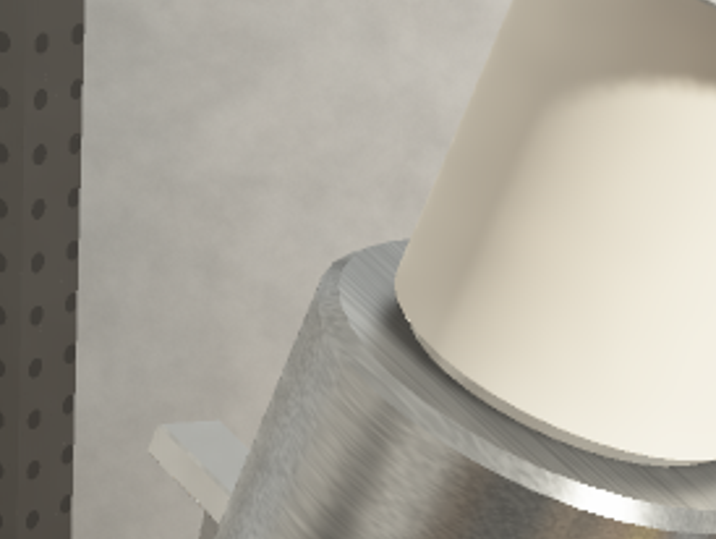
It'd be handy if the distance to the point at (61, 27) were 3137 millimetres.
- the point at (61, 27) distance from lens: 2369 millimetres
